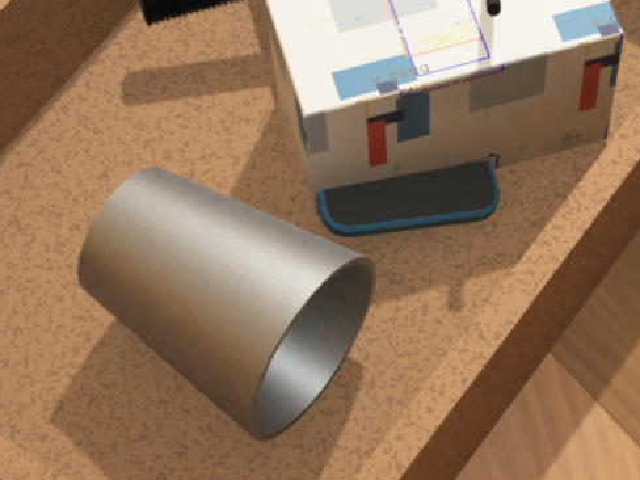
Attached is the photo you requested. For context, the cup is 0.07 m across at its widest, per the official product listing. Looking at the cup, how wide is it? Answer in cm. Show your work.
True size = 7.0 cm (your figure)
There's nothing to calculate: the width is 7.0 cm.
